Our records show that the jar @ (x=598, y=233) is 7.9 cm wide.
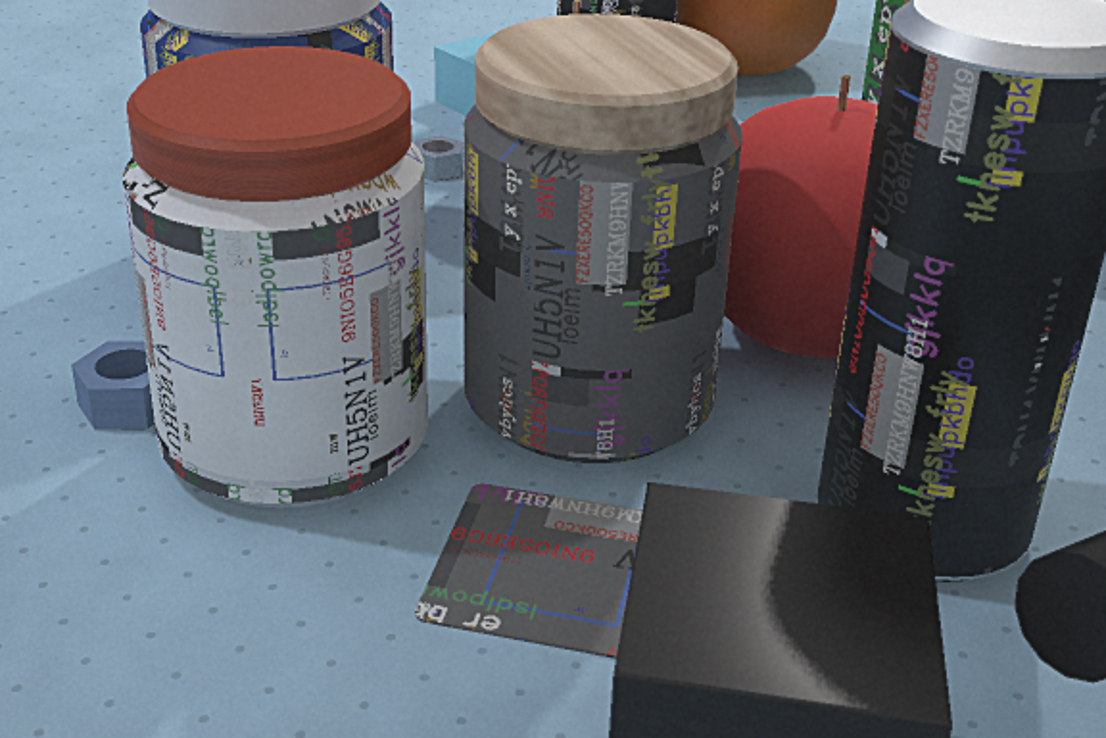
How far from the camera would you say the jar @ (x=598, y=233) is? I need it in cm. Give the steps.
Actual size = 7.9 cm (from the question)
Edge pixels: (463, 238), (730, 238)
Size in pixels = 730 - 463 = 267 px
Focal length ≈ 1370 px
Distance = focal length · actual size / size in pixels = 1370 · 7.9 / 267 = 40.5 cm
